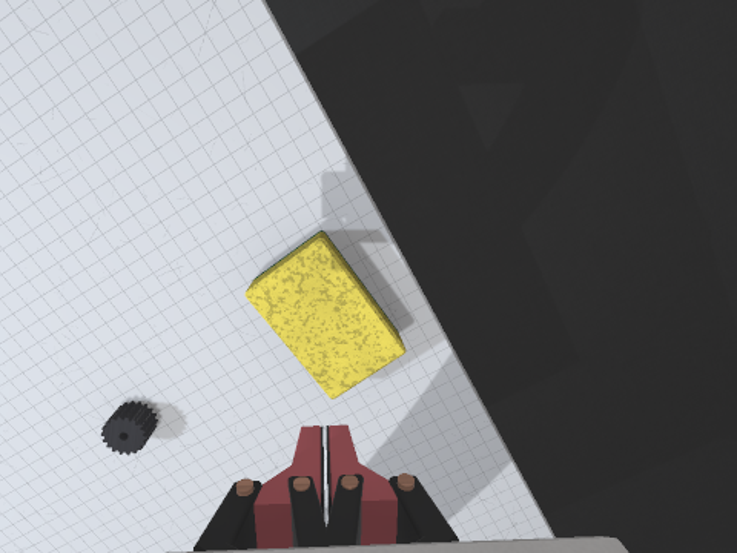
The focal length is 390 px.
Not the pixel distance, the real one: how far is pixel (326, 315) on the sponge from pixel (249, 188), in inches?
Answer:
It's about 3.7 inches.
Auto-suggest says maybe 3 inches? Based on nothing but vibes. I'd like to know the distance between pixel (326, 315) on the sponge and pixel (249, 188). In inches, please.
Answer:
About 3.7 inches apart.
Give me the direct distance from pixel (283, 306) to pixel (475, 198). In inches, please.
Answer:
Approximately 29 inches.
